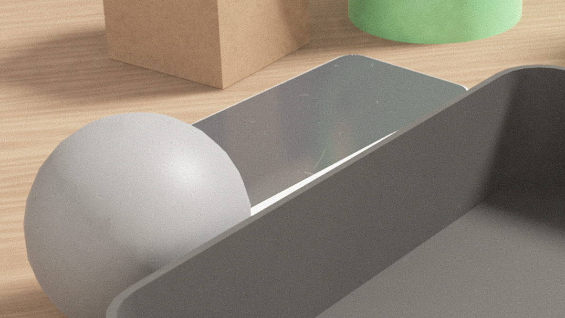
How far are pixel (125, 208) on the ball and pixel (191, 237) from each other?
Approximately 20 mm.
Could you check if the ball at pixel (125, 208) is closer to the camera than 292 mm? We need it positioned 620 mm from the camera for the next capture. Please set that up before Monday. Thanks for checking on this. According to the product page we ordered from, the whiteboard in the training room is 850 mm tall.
No
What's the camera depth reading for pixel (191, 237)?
About 371 mm from the camera.
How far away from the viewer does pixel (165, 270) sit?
Pixel (165, 270) sits about 350 mm away.
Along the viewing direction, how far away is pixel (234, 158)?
Roughly 494 mm.
